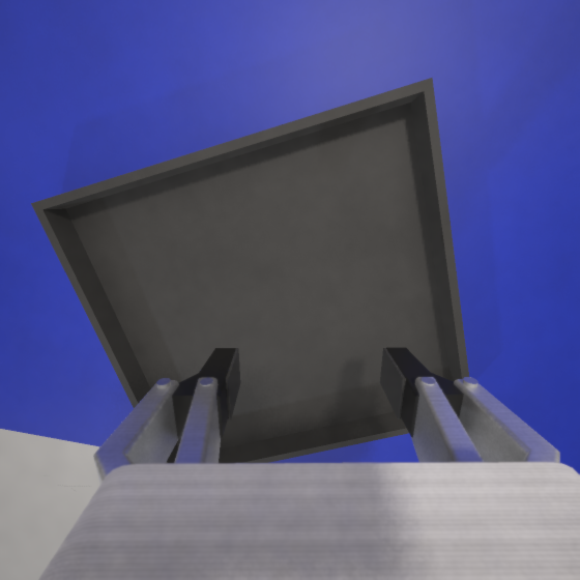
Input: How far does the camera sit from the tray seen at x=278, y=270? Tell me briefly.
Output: 6.8 inches, roughly.
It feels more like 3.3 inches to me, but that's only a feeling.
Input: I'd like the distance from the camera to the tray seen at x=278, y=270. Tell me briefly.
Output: Close to 6.8 inches.
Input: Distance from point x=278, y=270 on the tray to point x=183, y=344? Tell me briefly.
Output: 3 inches or so.
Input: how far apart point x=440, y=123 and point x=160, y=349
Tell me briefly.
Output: That's roughly 7.9 inches.
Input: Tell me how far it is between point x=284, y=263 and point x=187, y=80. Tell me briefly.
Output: Just about 4 inches.
